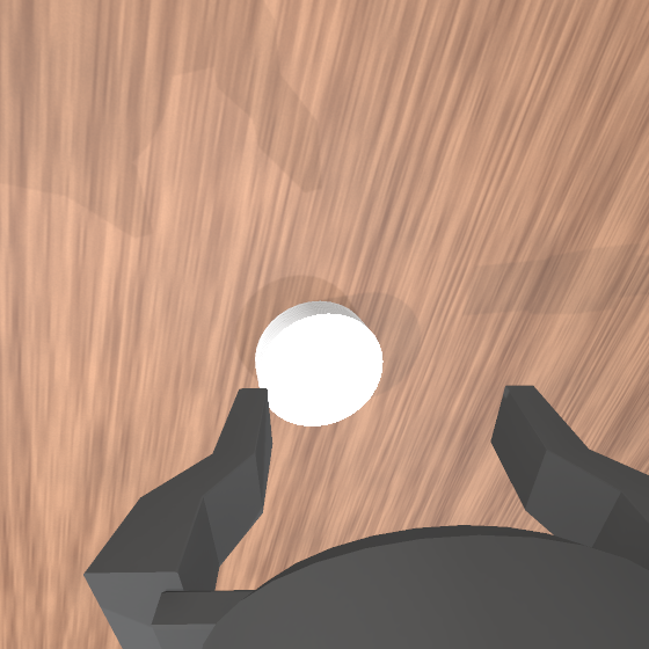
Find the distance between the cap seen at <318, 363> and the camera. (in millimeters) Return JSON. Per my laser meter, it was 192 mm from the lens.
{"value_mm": 192}
